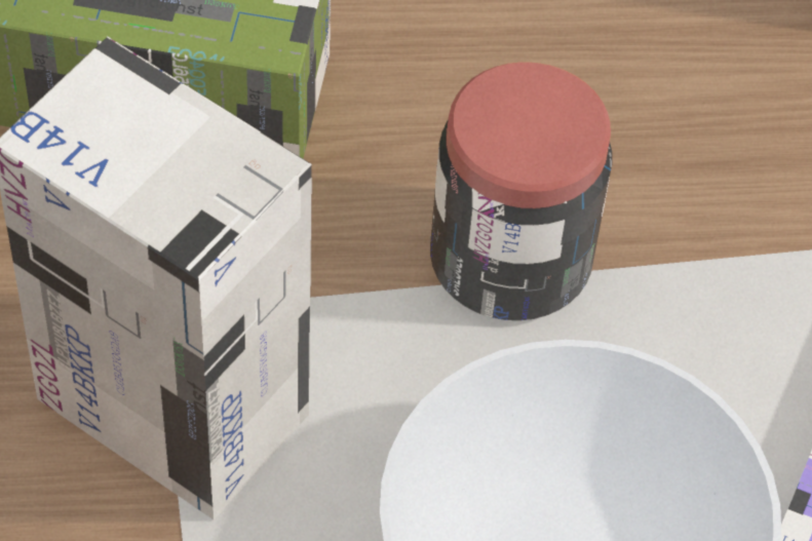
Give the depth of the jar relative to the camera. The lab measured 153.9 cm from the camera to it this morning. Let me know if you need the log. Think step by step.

Depth = 153.9 cm (as stated)
There's nothing to calculate: the depth is 153.9 cm.
